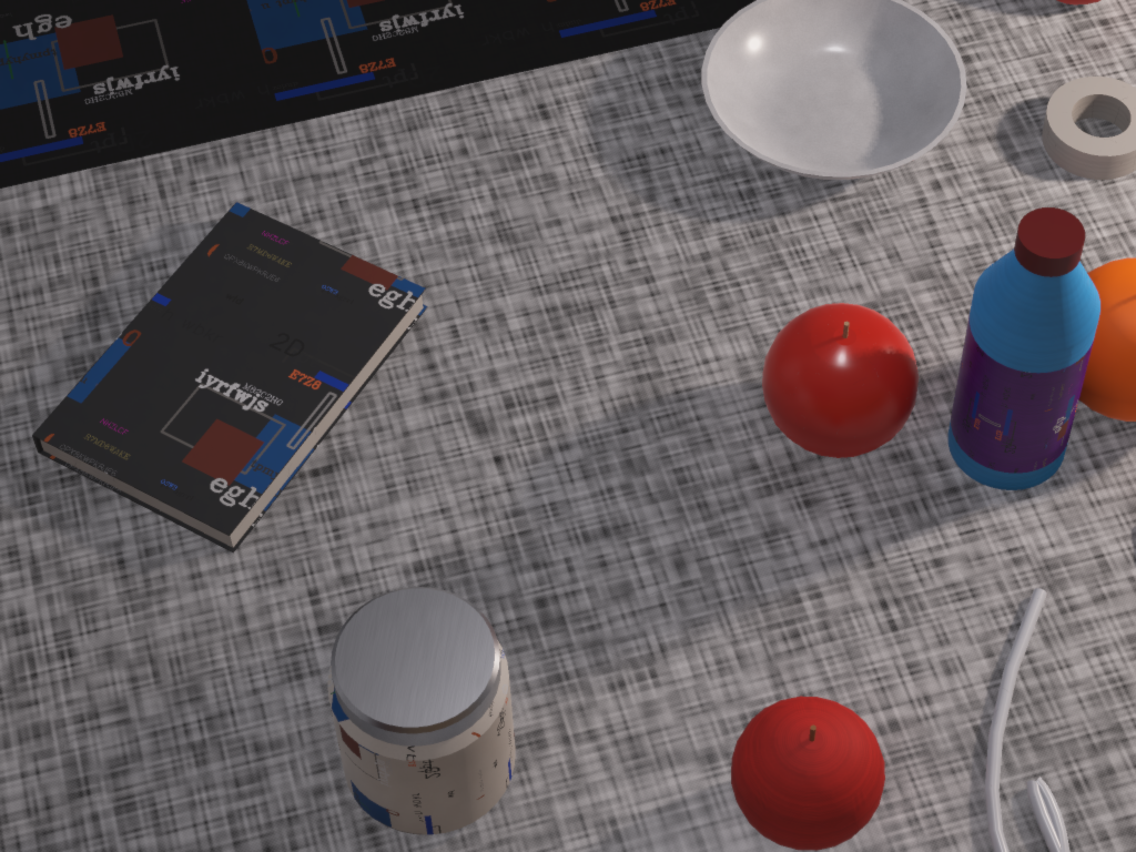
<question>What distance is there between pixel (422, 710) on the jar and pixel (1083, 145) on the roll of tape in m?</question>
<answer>0.52 m</answer>
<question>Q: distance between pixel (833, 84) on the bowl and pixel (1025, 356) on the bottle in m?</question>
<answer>0.3 m</answer>
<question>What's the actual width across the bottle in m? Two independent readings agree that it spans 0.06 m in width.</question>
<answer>0.06 m</answer>
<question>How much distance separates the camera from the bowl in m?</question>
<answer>1.42 m</answer>
